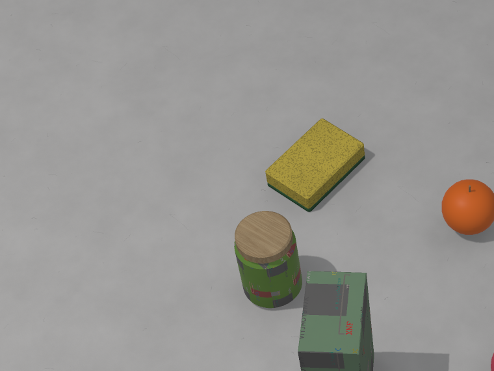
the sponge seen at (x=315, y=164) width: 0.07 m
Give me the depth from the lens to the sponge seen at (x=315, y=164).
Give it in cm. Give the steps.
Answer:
True span ~ 7.0 cm, as given
Edges: (295, 143), (336, 185)
Apparent span = sqrt((336 - 295)**2 + (185 - 143)**2) = 59 px
Focal length ~ 1420 px
Distance from the camera = focal length * true span / apparent span = 1420 * 7.0 / 59 = 168.5 cm
